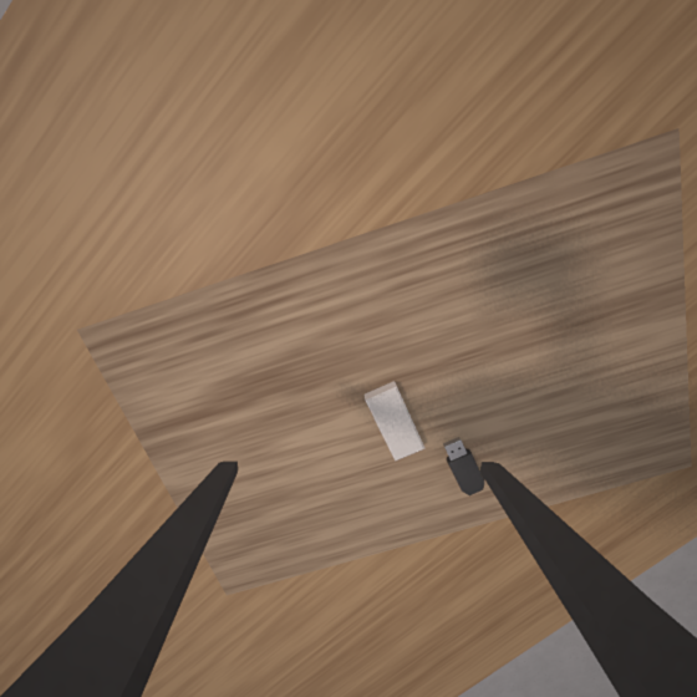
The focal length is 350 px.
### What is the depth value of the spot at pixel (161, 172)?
19.1 cm

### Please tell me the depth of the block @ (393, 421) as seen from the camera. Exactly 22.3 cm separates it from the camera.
22.3 cm

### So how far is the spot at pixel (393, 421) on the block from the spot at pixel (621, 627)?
15.6 cm

